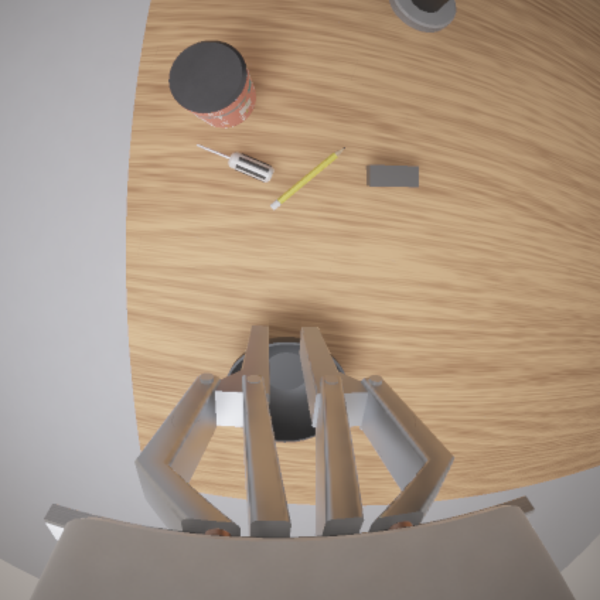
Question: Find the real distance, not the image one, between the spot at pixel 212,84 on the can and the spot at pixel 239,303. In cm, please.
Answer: Around 27 centimetres.

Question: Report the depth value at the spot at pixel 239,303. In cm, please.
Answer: Around 45 centimetres.

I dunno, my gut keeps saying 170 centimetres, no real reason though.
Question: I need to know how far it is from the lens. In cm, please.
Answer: Around 45 centimetres.

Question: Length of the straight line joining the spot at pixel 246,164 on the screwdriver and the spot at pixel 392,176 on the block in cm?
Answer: Around 17 centimetres.

